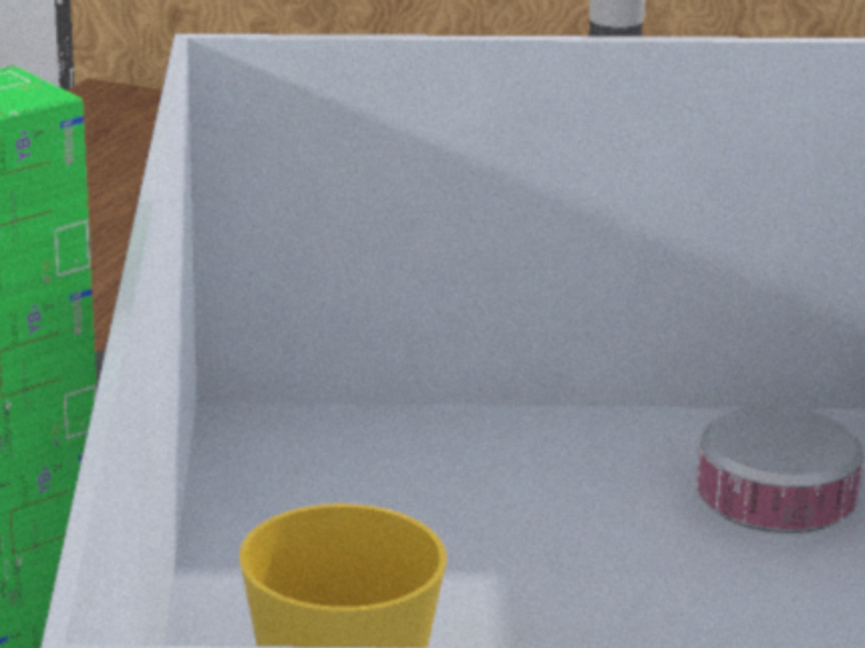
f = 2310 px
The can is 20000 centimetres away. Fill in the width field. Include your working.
20000 centimetres can't be right, so I'll go by the picture.
Depth ≈ 120.5 cm
Opposite edges: (698, 459), (860, 479)
Apparent size = √((860 - 698)² + (479 - 459)²) = 163 px
Physical size = depth × apparent size / focal length = 120.5 × 163 / 2310 = 8.5 cm
